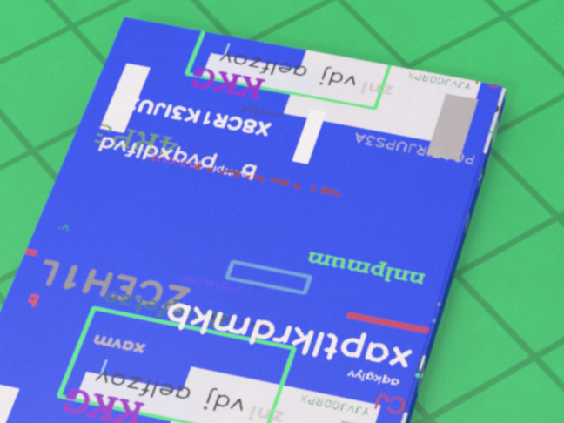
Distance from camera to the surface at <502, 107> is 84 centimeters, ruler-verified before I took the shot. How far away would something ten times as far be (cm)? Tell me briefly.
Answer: That would be 840 centimeters.
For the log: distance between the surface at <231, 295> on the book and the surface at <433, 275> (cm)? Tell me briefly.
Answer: From the surface at <231, 295> on the book to the surface at <433, 275> it is 5.4 centimeters.
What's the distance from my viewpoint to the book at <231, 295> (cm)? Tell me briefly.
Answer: In camera coordinates, the book at <231, 295> has a depth of 79.1 centimeters.
